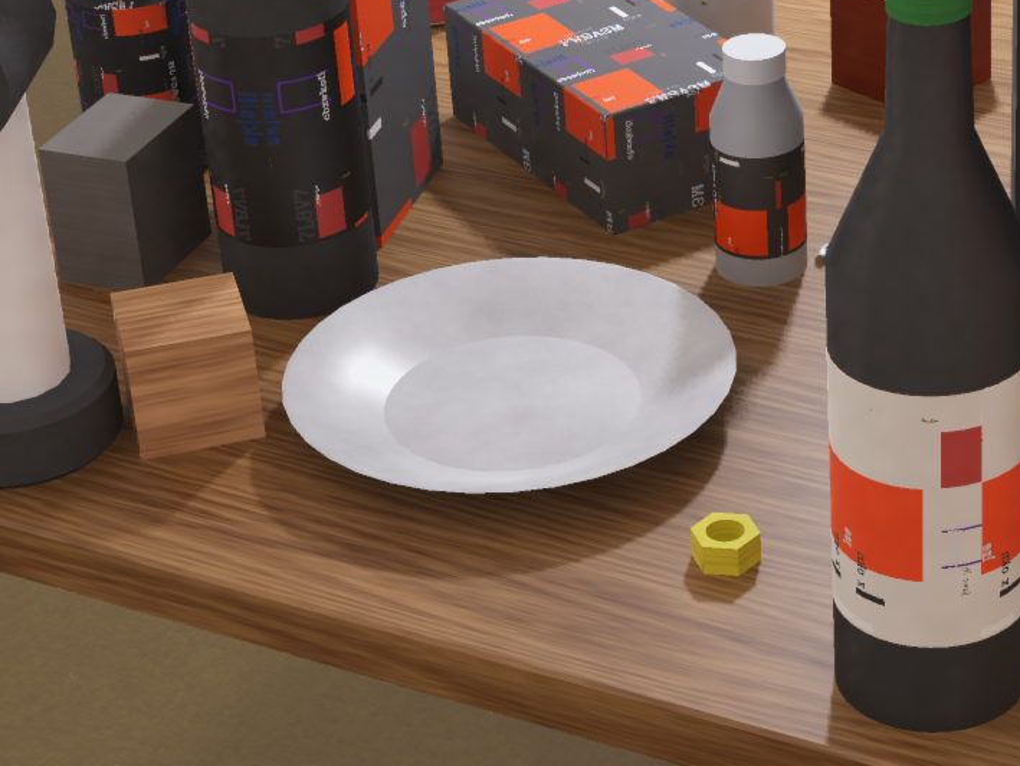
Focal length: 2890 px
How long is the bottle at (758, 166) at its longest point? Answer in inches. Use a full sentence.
The overall length of the bottle at (758, 166) works out to 4.9 in.
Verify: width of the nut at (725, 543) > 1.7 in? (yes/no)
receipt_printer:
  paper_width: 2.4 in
no
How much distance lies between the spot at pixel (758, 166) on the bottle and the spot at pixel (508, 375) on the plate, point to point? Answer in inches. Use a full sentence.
Measured in 3D, the distance from the spot at pixel (758, 166) on the bottle to the spot at pixel (508, 375) on the plate is 6.2 in.
